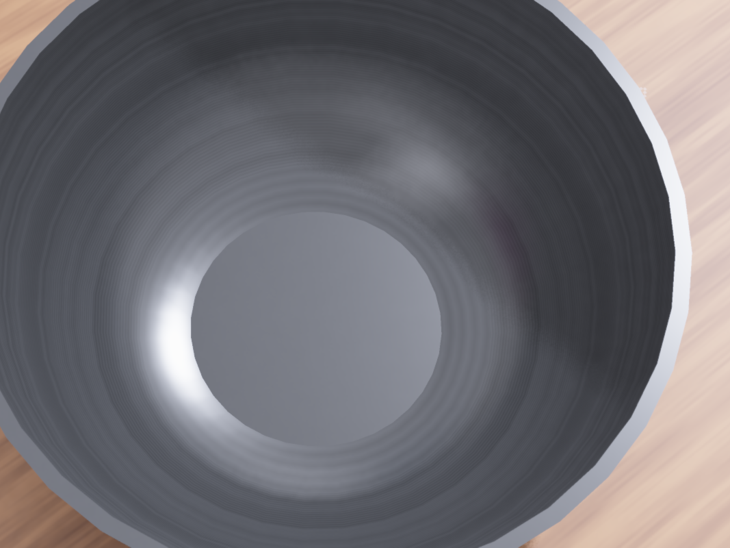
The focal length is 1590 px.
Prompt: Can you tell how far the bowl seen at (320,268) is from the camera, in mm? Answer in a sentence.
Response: The depth of the bowl seen at (320,268) is 341 millimetres.

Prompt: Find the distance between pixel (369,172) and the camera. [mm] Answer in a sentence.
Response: Along the camera's viewing axis, pixel (369,172) is 349 millimetres out.

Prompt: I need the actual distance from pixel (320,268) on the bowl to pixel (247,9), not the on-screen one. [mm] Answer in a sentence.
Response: The vector from pixel (320,268) on the bowl to pixel (247,9) has a length of 57 millimetres.

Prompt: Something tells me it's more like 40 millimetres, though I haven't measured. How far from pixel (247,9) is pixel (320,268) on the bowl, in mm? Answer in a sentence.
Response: The 3D distance between pixel (320,268) on the bowl and pixel (247,9) comes to 57 millimetres.

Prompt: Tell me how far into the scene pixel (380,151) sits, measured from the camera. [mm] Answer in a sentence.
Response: The depth at pixel (380,151) is 347 millimetres.

